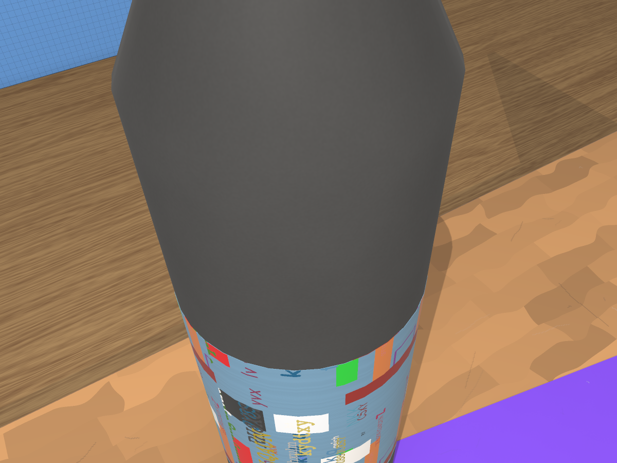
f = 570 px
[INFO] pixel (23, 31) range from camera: 73.8 inches.
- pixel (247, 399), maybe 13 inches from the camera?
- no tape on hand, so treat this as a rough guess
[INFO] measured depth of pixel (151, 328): 49 inches.
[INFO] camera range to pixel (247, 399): 7.5 inches.
